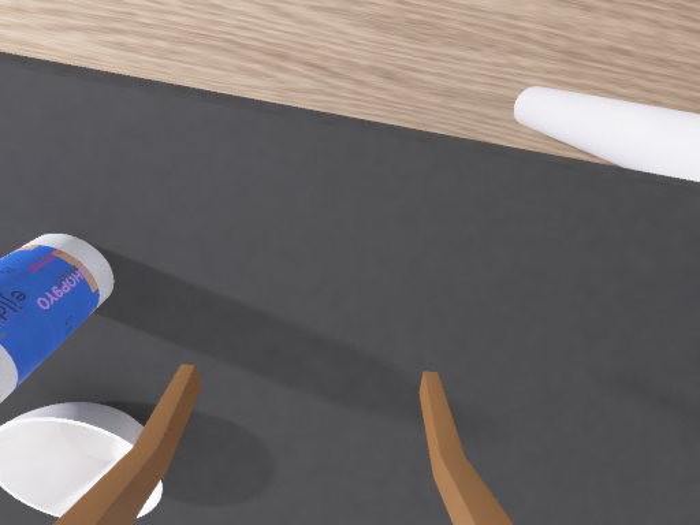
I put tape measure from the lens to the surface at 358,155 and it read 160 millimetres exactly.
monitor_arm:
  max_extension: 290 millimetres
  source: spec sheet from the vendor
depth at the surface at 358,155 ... 160 millimetres
